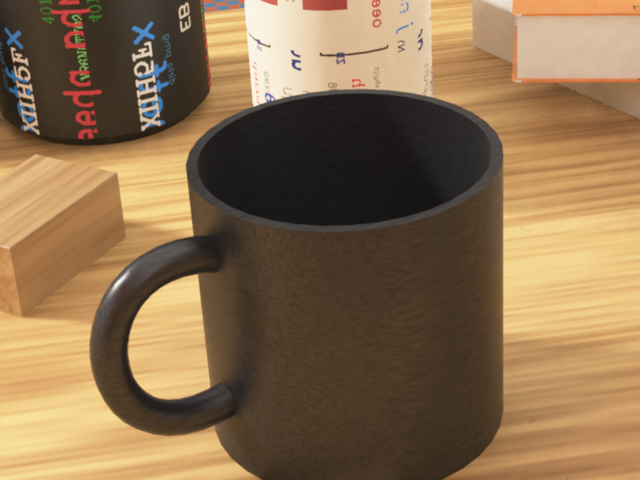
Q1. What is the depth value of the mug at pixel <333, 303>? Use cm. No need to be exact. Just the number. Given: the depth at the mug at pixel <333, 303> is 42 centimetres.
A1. 42

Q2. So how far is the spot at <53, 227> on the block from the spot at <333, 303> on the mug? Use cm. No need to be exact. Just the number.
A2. 17

